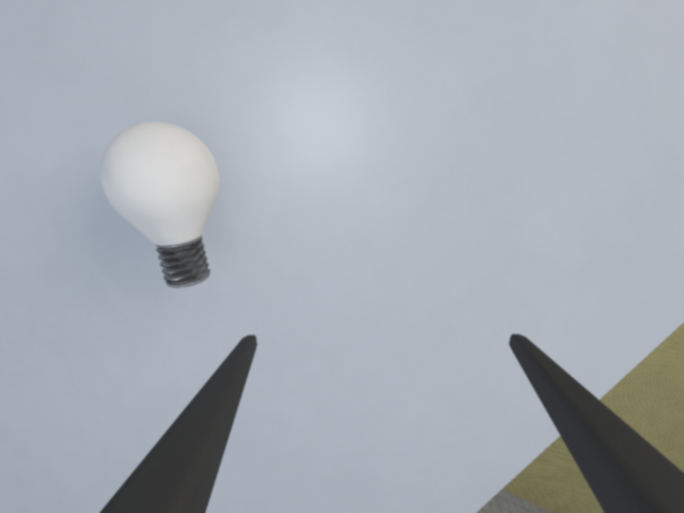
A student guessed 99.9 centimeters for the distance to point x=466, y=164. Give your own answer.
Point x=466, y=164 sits 22.1 centimeters from the camera.
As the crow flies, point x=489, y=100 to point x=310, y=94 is 9.9 centimeters.
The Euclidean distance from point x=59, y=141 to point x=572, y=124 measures 29.6 centimeters.
